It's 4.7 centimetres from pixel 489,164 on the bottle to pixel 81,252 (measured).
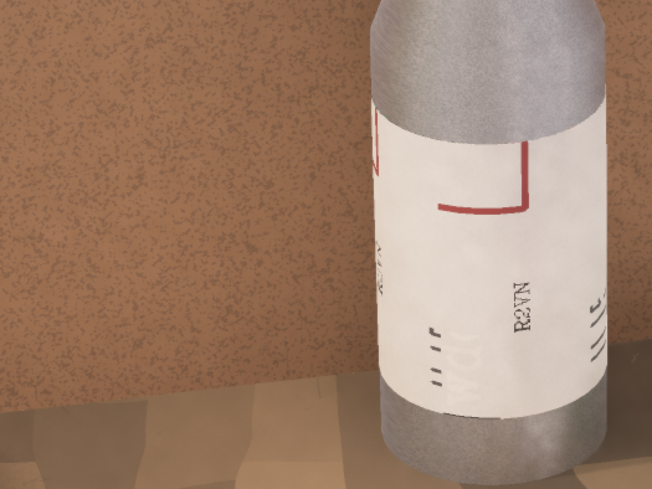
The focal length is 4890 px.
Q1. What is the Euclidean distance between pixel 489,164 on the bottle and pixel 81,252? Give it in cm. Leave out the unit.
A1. 4.7

